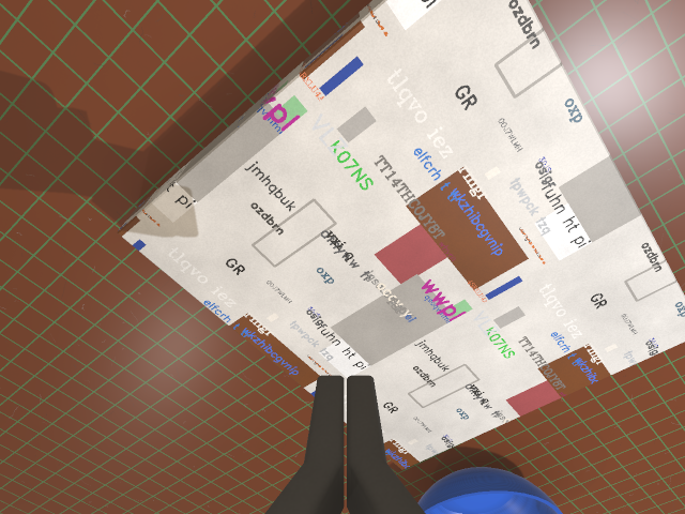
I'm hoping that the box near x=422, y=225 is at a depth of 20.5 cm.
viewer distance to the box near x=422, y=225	23 cm
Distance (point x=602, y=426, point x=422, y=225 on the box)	23.6 cm
